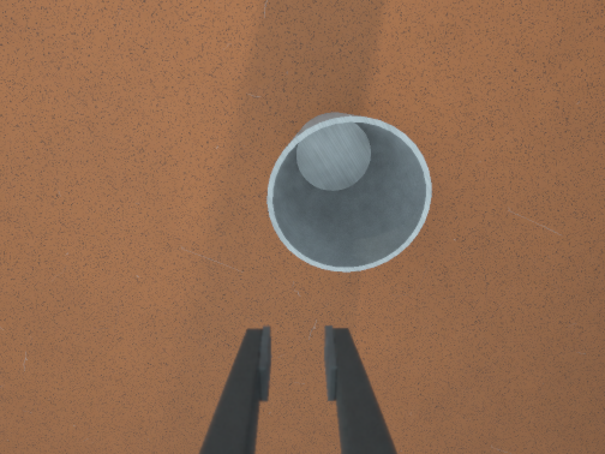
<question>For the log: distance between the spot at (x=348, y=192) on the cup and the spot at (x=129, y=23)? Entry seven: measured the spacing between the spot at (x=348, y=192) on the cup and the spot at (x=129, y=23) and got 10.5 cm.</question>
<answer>10.5 cm</answer>
